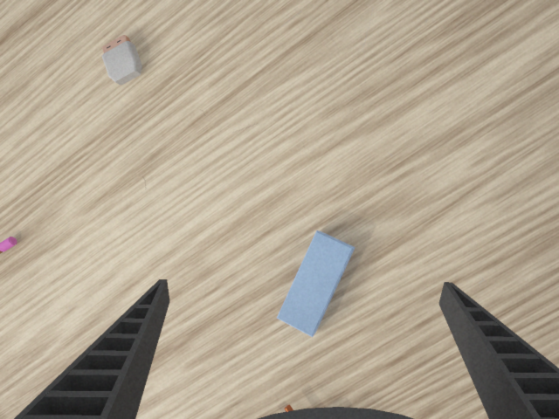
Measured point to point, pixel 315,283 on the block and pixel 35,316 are 223 mm apart.
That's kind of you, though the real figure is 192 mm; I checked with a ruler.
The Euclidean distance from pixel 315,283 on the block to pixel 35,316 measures 192 mm.
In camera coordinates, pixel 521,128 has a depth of 214 mm.
